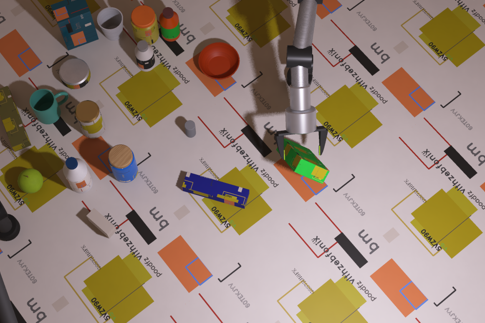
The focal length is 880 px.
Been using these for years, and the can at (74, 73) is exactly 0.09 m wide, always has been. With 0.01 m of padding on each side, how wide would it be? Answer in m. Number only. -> 0.11
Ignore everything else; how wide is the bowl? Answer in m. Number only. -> 0.12
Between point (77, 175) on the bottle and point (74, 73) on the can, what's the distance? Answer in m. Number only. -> 0.37
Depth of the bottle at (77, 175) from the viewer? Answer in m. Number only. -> 2.44
